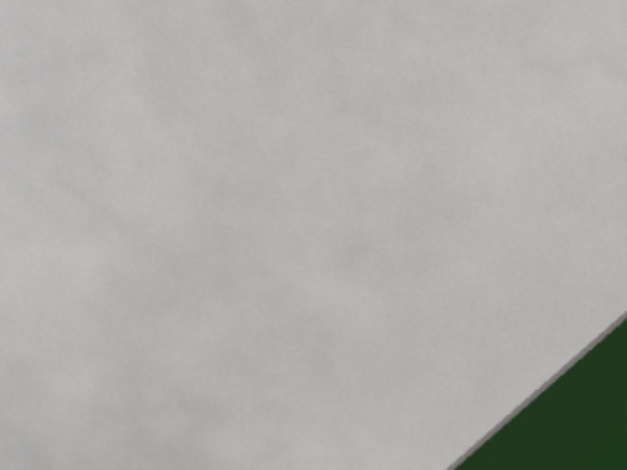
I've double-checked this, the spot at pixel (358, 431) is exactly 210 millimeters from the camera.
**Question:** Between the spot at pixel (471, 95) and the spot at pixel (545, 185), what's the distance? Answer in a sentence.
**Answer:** The Euclidean distance from the spot at pixel (471, 95) to the spot at pixel (545, 185) measures 19 millimeters.

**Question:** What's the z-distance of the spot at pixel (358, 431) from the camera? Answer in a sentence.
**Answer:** Along the camera's viewing axis, the spot at pixel (358, 431) is 210 millimeters out.

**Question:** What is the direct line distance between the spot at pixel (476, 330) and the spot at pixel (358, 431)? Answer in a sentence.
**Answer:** The vector from the spot at pixel (476, 330) to the spot at pixel (358, 431) has a length of 29 millimeters.

